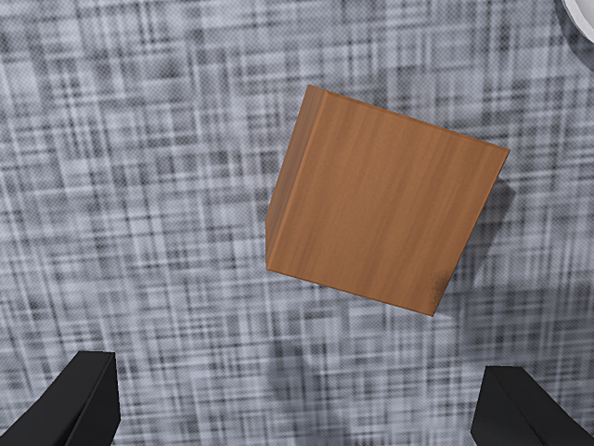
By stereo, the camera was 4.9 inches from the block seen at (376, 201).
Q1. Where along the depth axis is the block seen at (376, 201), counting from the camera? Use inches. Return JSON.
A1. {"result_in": 4.9}

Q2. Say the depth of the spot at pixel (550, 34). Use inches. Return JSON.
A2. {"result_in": 6.4}

